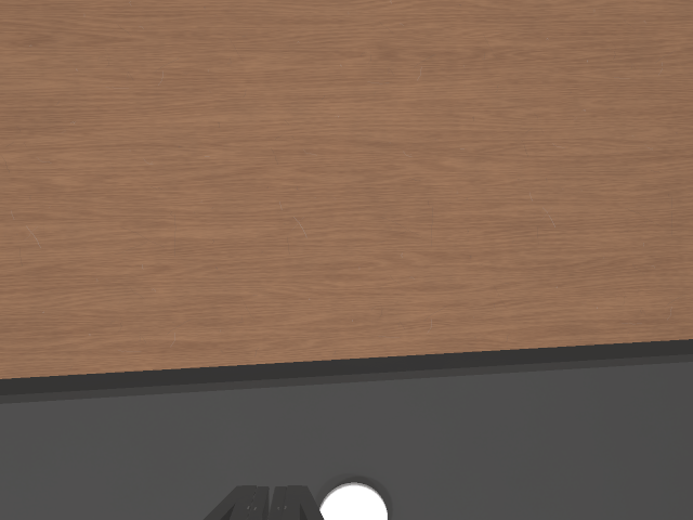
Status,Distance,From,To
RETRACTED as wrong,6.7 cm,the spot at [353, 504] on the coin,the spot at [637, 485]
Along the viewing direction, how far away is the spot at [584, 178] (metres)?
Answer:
0.876
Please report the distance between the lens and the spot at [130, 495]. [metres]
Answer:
0.166
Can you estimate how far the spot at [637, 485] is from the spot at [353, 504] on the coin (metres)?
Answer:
0.09
